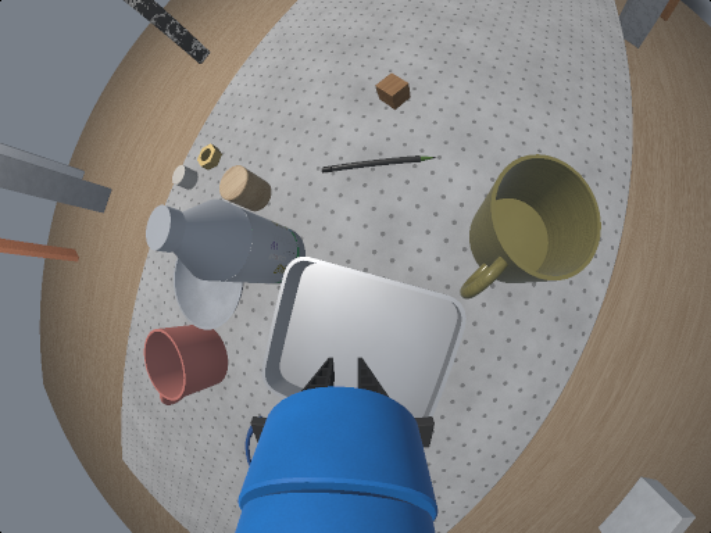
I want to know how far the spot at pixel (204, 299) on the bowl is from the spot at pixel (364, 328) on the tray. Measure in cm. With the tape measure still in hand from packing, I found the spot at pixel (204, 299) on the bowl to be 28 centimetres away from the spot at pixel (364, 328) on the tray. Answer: 28 cm
